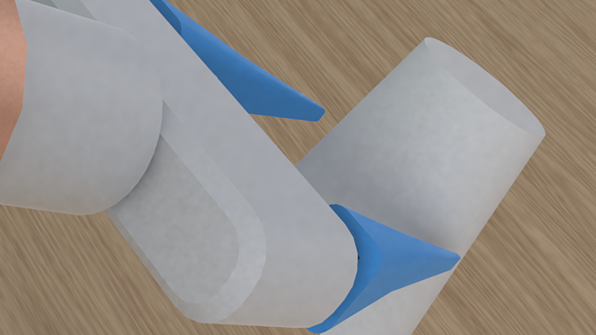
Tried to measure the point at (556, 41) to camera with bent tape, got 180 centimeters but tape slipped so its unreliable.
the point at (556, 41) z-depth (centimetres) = 241.6
